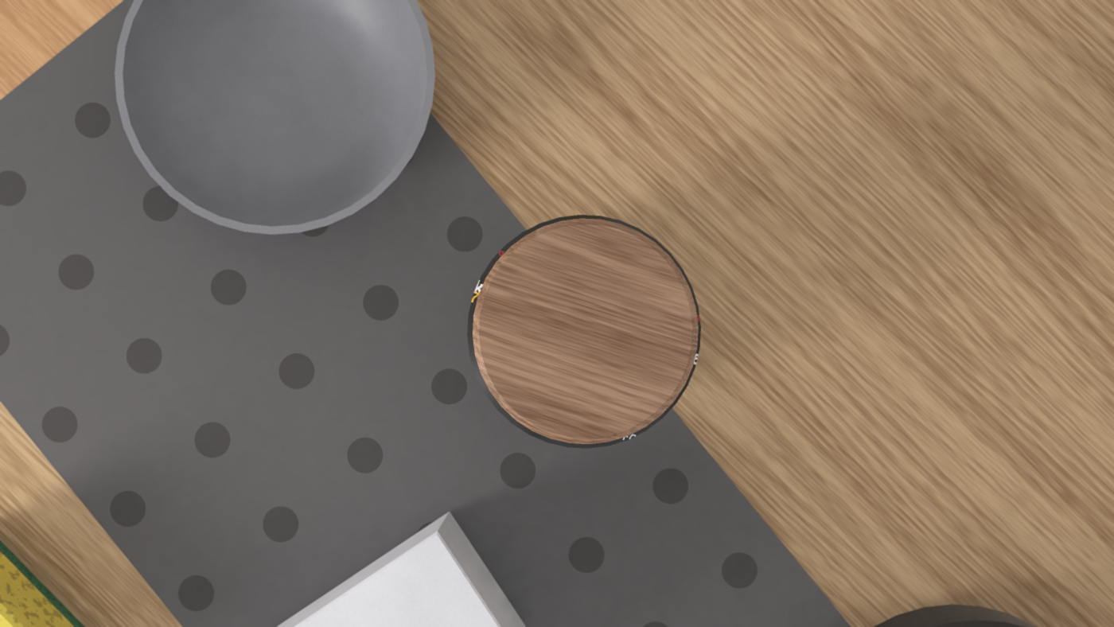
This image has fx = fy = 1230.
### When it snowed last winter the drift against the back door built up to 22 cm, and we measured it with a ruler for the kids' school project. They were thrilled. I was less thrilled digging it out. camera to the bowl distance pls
~48.9 cm.

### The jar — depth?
~36.2 cm.

